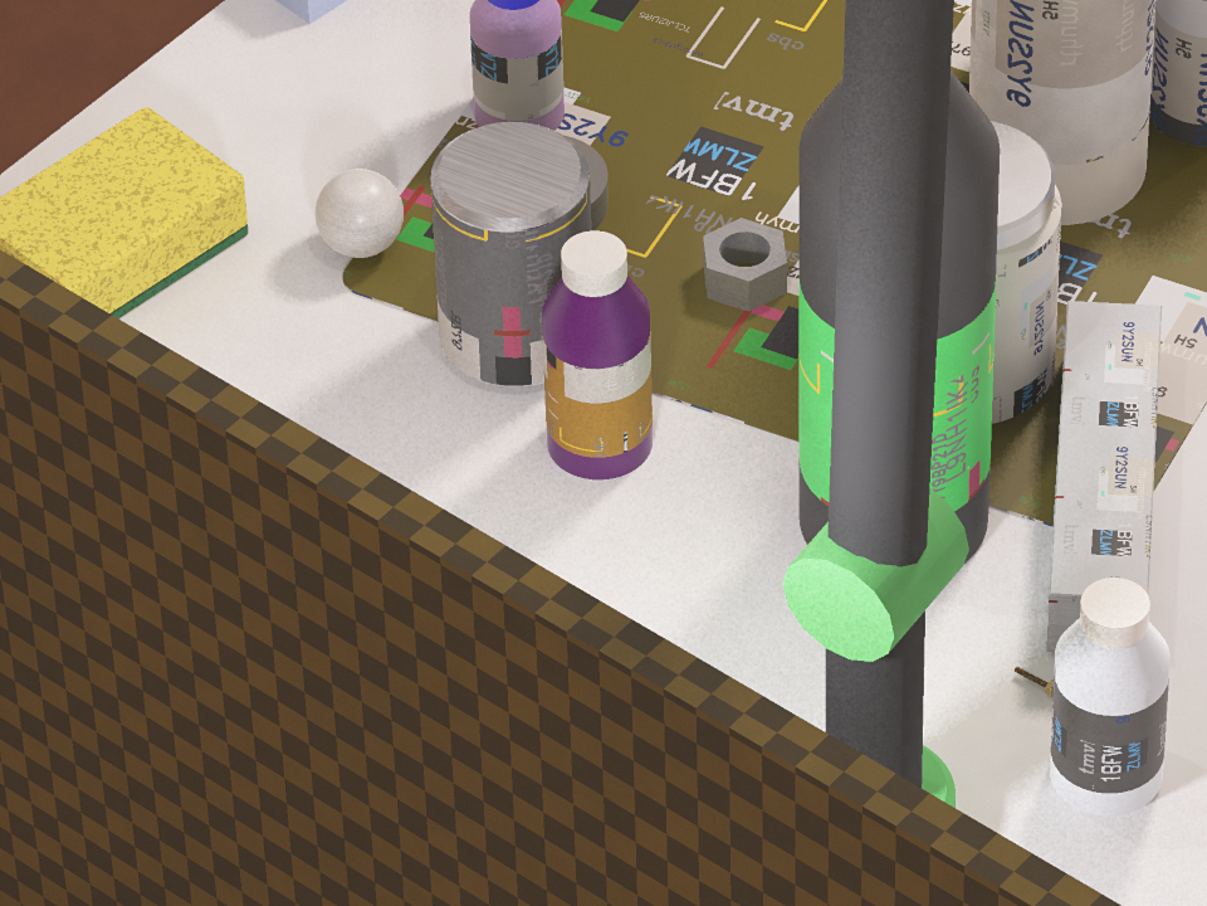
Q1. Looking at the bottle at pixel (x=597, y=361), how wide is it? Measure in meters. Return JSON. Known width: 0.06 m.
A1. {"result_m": 0.06}

